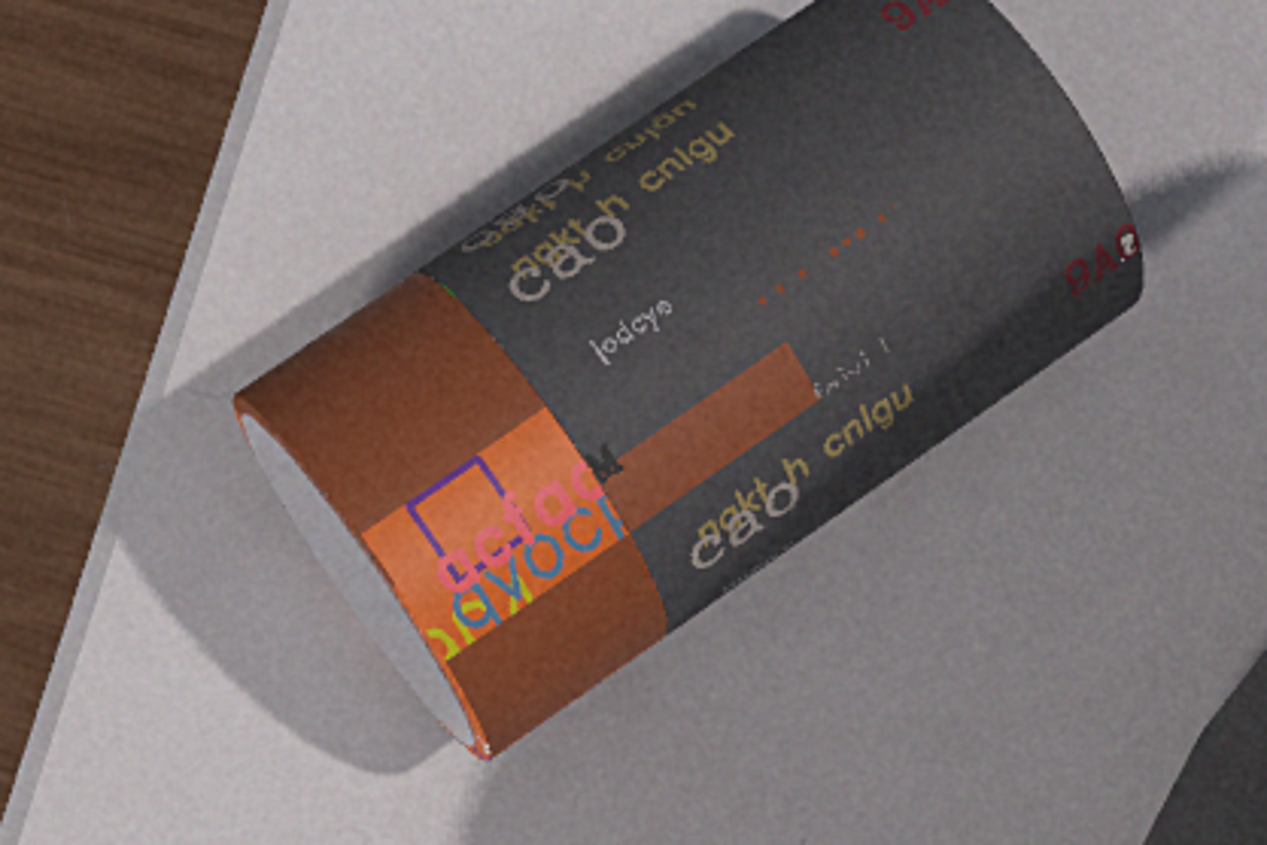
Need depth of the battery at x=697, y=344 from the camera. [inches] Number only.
11.4
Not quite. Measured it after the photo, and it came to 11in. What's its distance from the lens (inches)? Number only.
11
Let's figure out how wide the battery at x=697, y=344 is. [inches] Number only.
1.2
